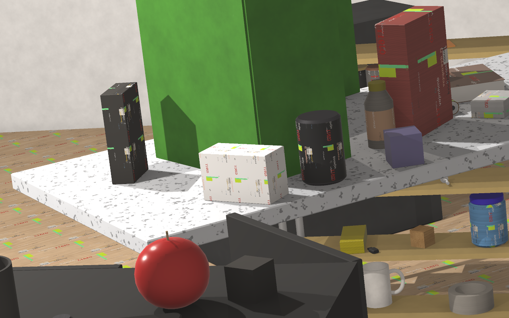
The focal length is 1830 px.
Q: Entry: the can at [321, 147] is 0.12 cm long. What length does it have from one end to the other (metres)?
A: That 0.12 cm doesn't fit this picture. I'd estimate 0.12 m.
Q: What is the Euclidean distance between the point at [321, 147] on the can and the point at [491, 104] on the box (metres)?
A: 0.45 m
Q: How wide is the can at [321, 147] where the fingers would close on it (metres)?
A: 0.07 m
